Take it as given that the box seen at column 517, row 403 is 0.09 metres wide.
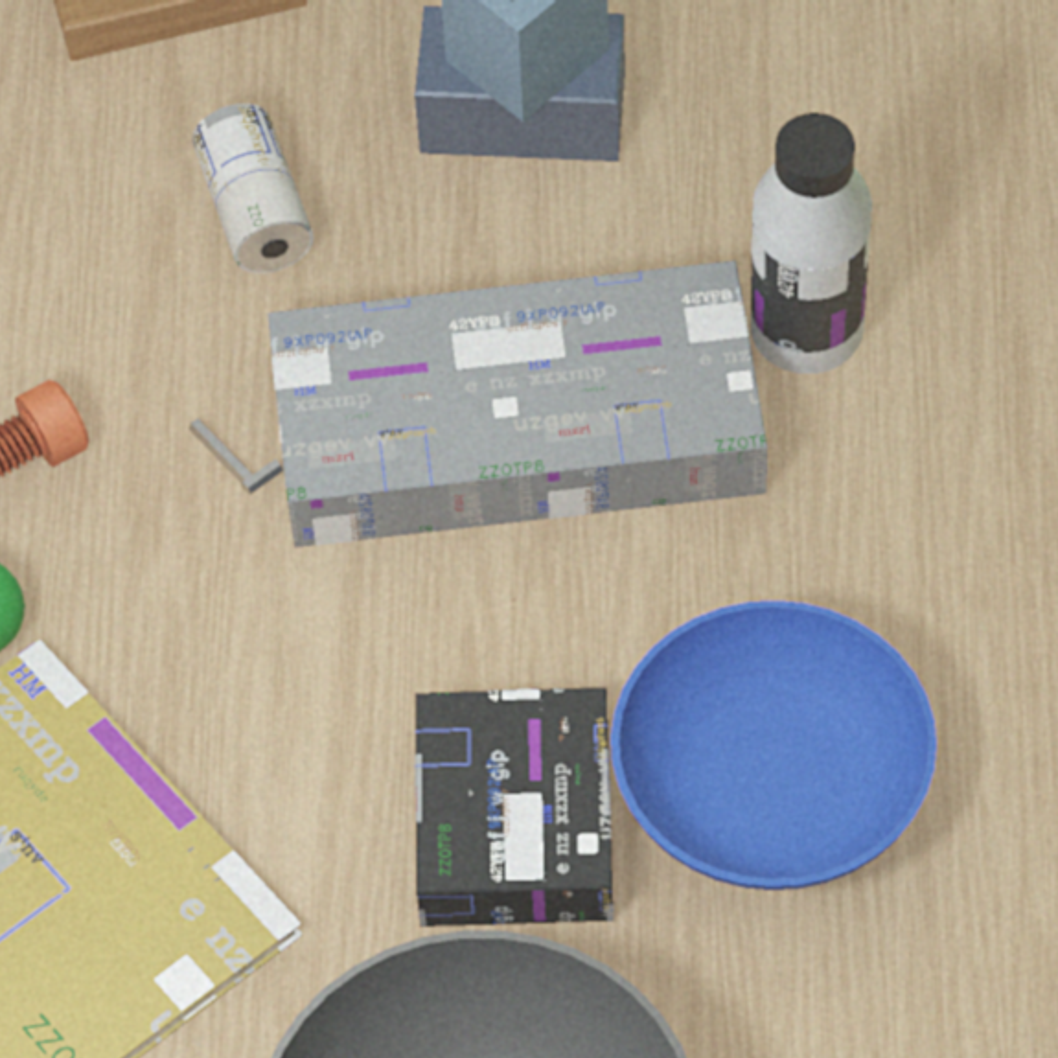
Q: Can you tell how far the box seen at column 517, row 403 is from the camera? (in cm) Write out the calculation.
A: Physical size ≈ 9.0 cm (as stated)
Opposite edges: (506, 286), (532, 520)
Size in the image = sqrt((532 - 506)^2 + (520 - 286)^2) = 235 px
Focal length ≈ 4370 px
Depth = focal length * physical size / size in the image = 4370 * 9.0 / 235 = 167.4 cm
